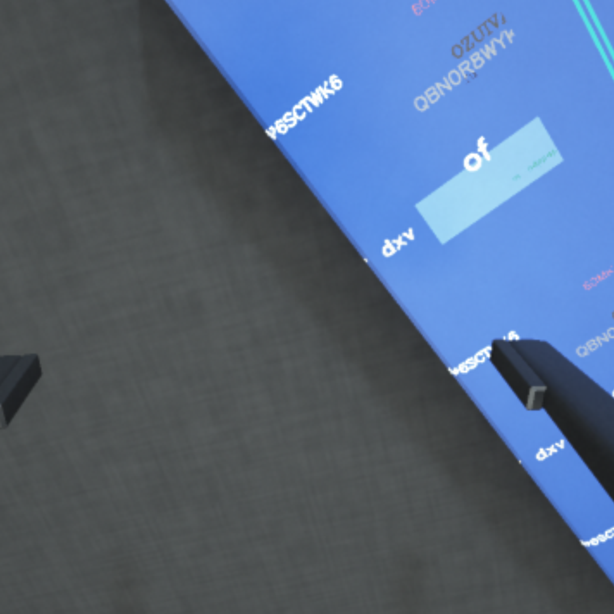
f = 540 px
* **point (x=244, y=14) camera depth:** 9.4 cm
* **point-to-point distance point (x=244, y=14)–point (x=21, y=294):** 8.6 cm
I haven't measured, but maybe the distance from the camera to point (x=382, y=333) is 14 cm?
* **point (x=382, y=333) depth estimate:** 14.2 cm
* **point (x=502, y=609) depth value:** 18.8 cm
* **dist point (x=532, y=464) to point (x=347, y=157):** 9.2 cm
